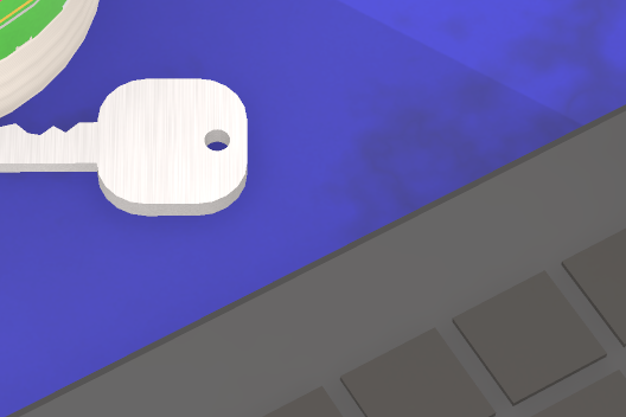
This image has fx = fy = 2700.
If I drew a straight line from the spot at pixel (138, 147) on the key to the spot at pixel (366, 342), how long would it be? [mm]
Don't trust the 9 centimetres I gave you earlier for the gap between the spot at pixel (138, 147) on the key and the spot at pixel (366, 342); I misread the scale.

53 mm.

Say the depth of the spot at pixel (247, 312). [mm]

392 mm.

